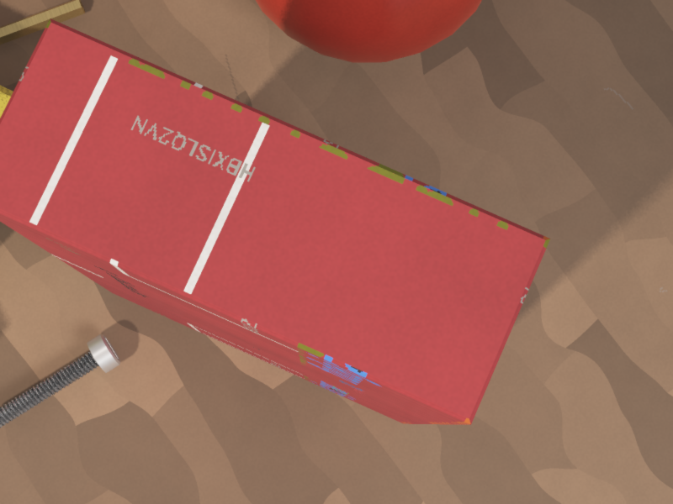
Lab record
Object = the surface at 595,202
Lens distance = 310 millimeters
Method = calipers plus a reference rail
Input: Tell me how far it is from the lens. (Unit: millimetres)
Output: 310
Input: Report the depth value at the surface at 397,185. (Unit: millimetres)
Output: 175
